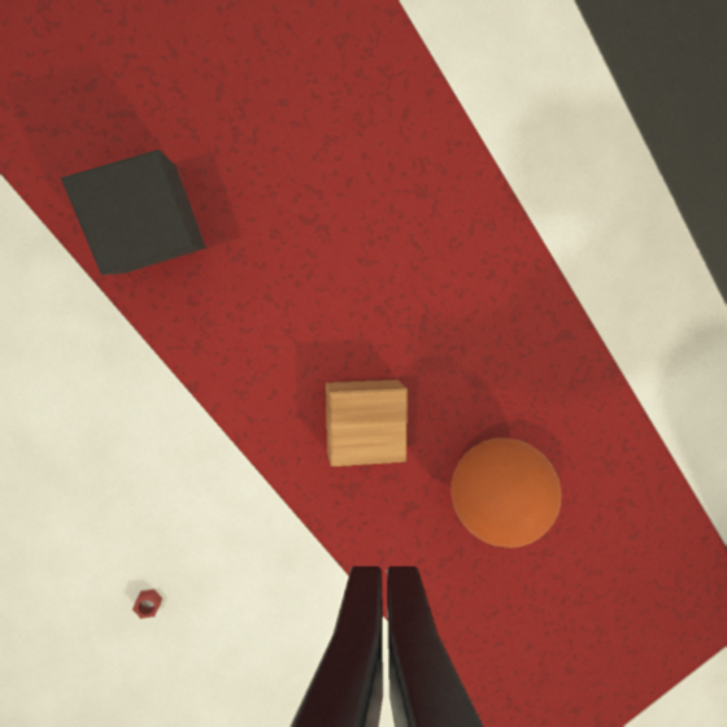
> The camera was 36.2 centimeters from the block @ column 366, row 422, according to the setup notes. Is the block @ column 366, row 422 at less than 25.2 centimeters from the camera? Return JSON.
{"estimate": false}
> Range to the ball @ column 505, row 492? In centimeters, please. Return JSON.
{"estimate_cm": 34.4}
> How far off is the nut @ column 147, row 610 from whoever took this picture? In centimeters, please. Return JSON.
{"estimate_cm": 38.9}
